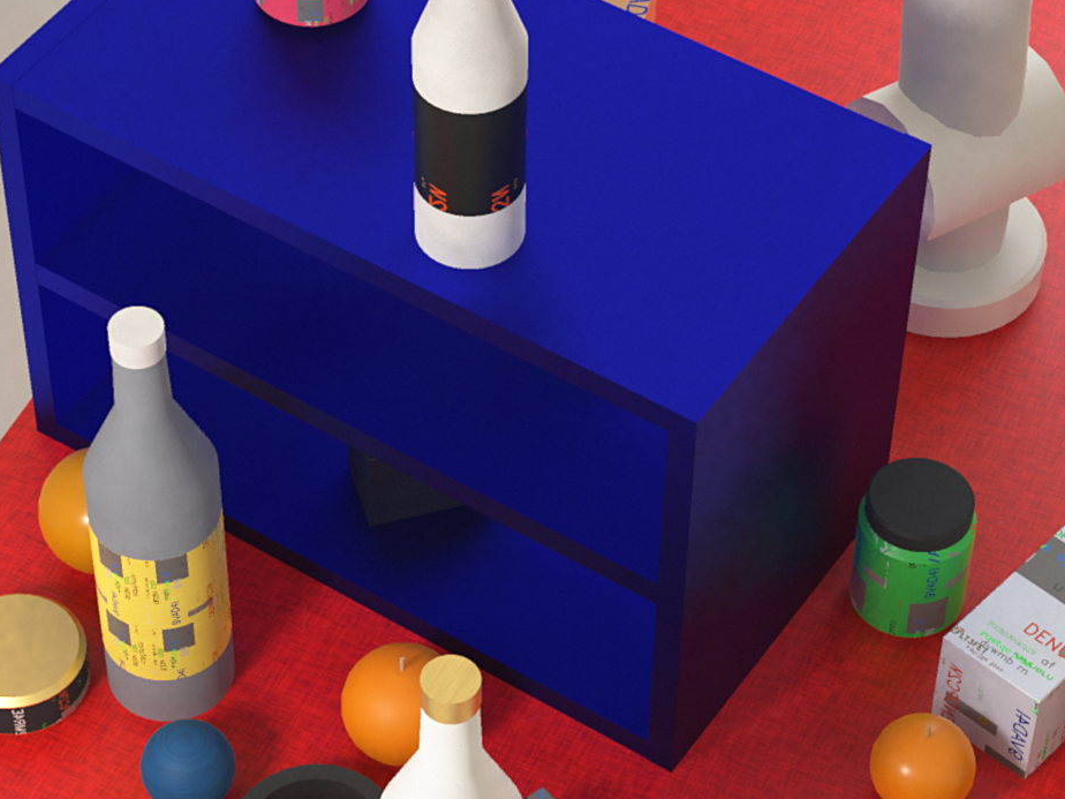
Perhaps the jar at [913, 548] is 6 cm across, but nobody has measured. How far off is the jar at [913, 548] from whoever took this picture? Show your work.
Physical size ≈ 6.8 cm
Edge pixels: (855, 539), (970, 554)
Apparent size = √((970 − 855)² + (554 − 539)²) = 116 px
Focal length ≈ 3500 px
Depth = focal length × physical size ÷ apparent size = 3500 × 6.8 ÷ 116 = 205.2 cm
